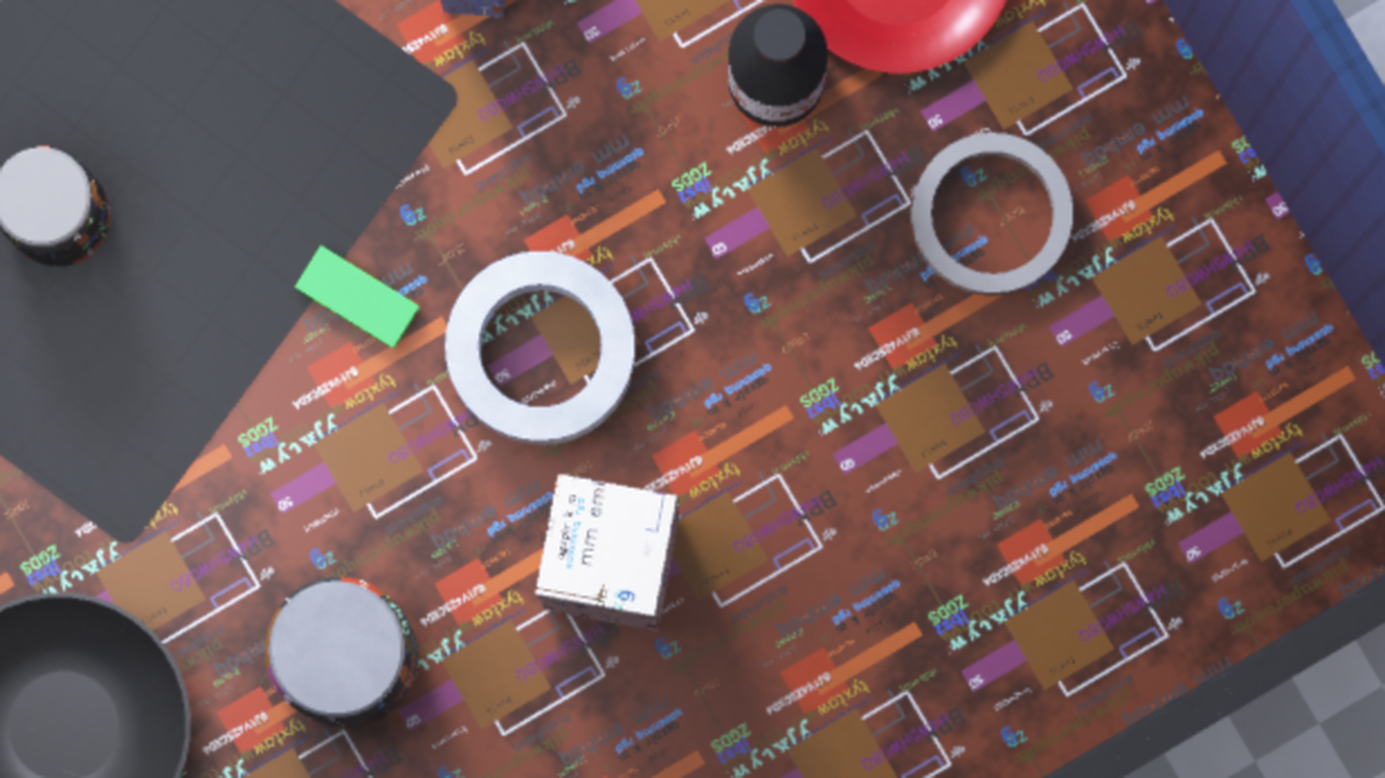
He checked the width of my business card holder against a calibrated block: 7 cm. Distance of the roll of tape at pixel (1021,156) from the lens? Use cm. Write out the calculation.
Real size: about 9.7 cm
Edges: (913, 213), (1071, 213)
Apparent size = 1071 - 913 = 158 px
Focal length: about 7350 px
Distance from the camera = focal length * real size / apparent size = 7350 * 9.7 / 158 = 451.2 cm
